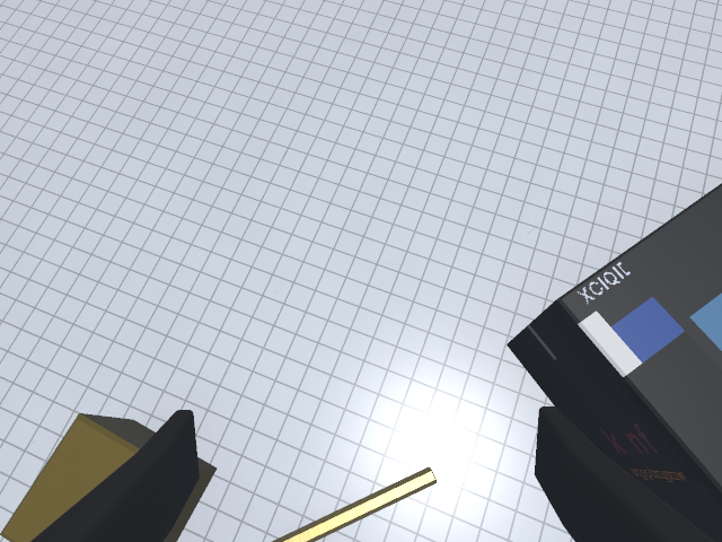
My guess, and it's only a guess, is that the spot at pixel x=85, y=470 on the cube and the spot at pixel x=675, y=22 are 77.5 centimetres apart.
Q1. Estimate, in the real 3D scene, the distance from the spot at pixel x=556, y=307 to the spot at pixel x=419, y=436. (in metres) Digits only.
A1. 0.079

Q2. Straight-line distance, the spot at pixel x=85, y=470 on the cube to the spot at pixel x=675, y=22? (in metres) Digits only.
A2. 0.323

